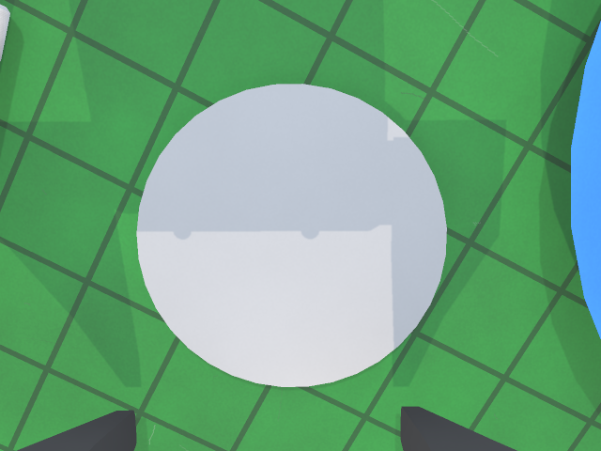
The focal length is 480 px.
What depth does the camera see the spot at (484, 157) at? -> 13.6 centimeters
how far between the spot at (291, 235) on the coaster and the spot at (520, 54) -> 7.9 centimeters
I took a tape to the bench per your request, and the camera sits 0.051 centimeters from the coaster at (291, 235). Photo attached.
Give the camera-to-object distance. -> About 13.7 centimeters, going by the photo. Is 0.051 centimeters a typo?
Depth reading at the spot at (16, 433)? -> 15.3 centimeters
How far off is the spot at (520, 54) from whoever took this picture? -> 13.1 centimeters
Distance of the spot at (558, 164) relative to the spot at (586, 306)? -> 4.4 centimeters
